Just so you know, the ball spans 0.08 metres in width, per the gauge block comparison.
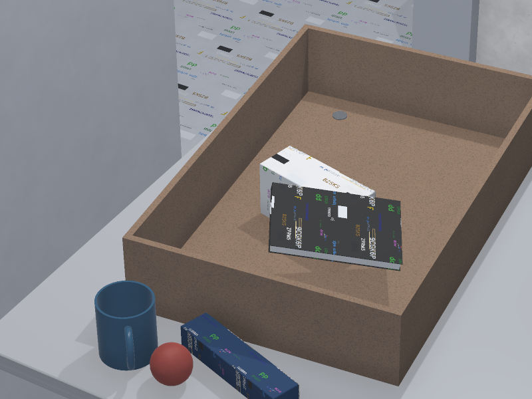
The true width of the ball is 0.08 metres.
